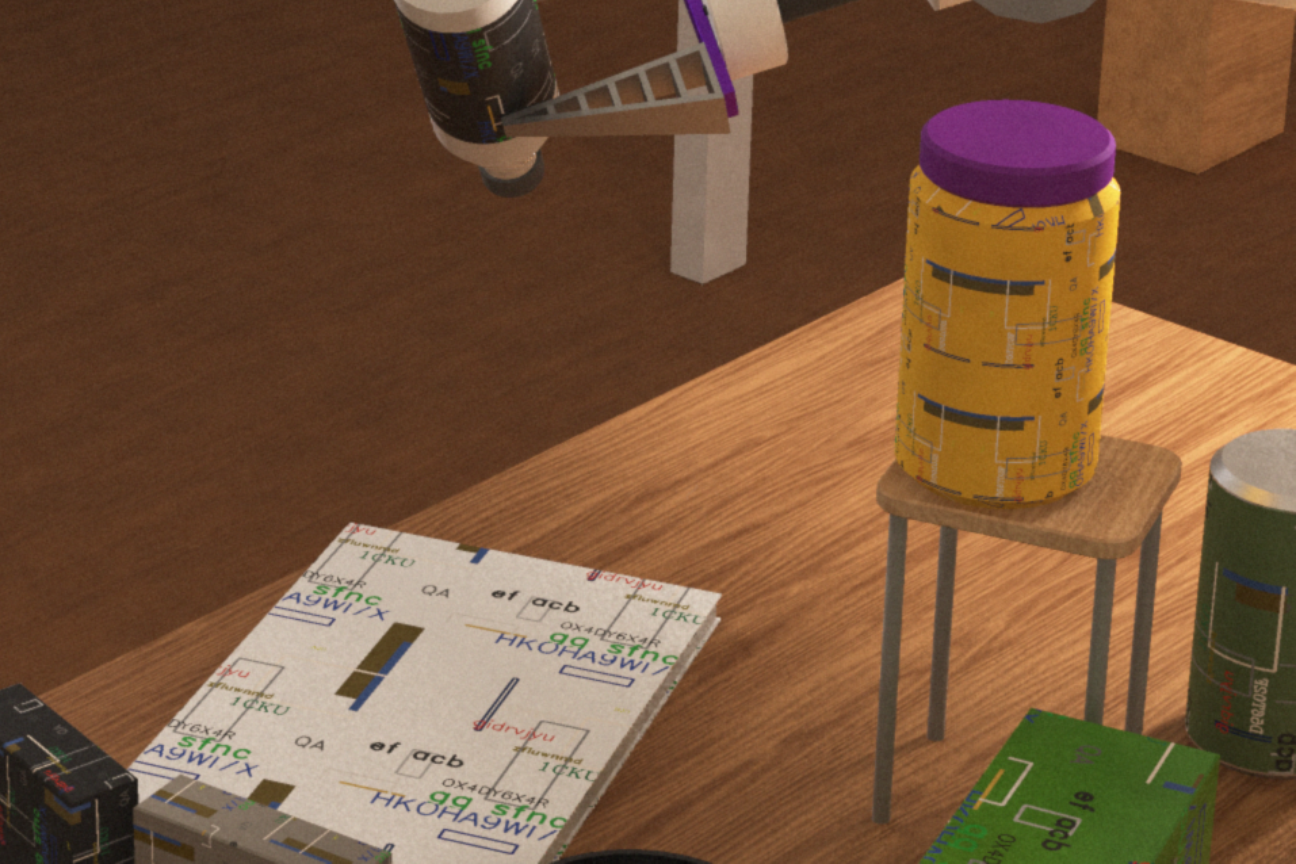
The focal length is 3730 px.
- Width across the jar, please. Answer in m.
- 0.07 m
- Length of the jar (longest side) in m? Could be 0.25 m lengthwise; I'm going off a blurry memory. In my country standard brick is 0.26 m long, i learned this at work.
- 0.15 m
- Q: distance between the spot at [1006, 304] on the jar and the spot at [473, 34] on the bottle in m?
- 0.37 m
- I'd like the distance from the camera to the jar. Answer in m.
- 1.3 m
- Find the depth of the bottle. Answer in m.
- 1.59 m
